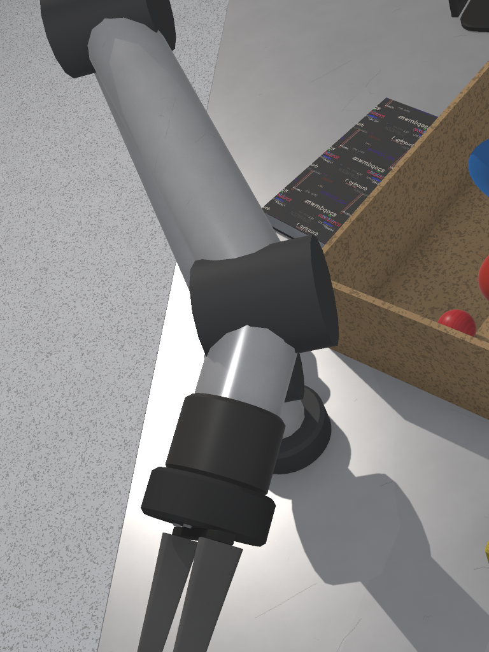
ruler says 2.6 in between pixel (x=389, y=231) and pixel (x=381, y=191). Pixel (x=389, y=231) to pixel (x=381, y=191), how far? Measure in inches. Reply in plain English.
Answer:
2.6 in, going by the figure you gave.
